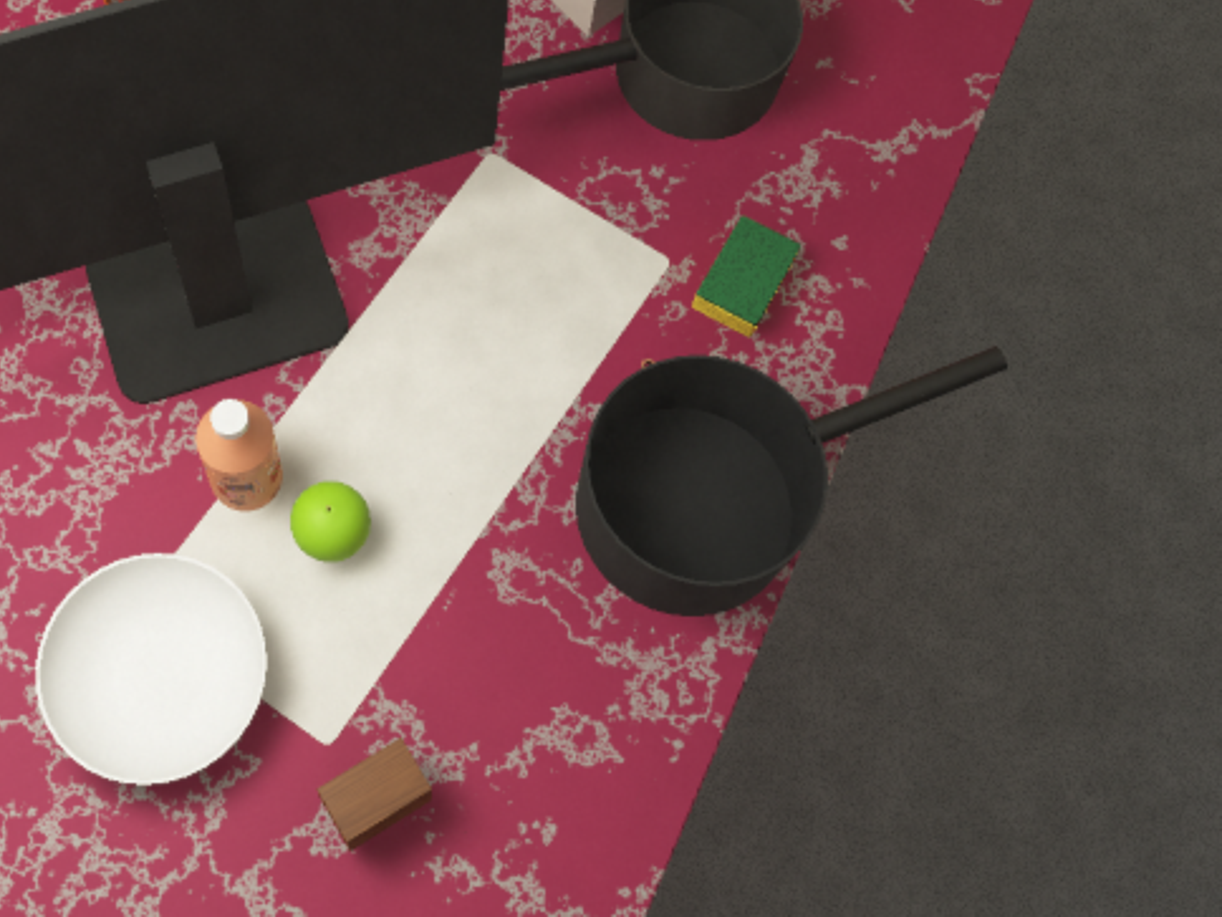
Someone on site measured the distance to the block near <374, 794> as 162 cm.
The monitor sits 160 cm from the camera.
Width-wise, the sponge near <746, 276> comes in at 8 cm.
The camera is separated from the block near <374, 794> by 162 cm.
